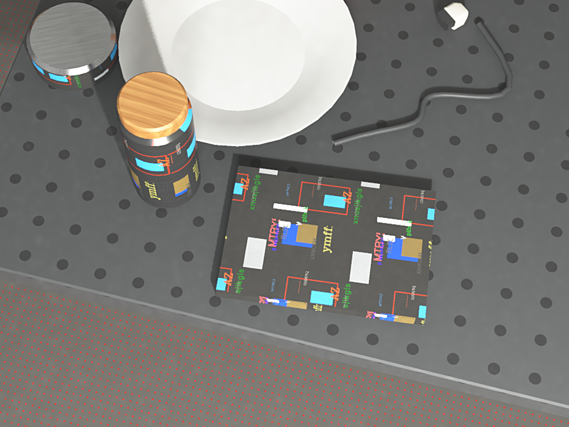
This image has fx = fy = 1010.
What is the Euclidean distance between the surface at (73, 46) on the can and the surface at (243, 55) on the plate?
6.4 inches
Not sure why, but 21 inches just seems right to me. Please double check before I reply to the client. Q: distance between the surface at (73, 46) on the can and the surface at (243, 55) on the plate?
6.4 inches
